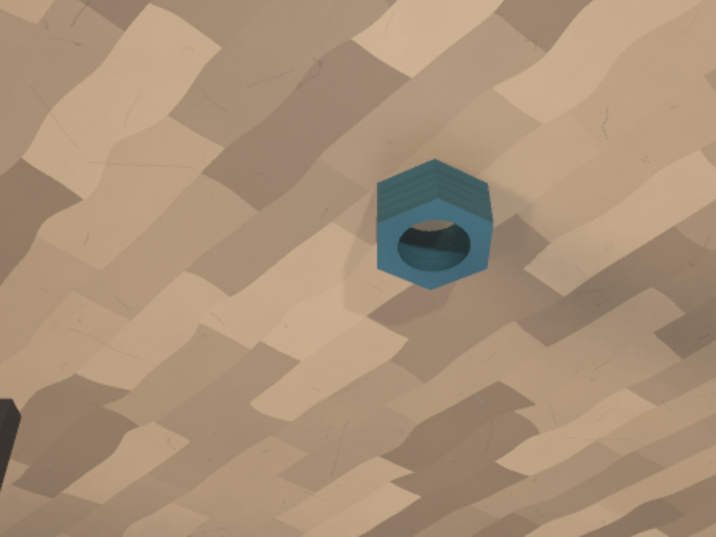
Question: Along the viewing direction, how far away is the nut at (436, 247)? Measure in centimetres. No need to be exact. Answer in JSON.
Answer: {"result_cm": 22}

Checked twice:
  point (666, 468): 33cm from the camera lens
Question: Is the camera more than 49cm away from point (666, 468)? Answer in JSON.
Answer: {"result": false}

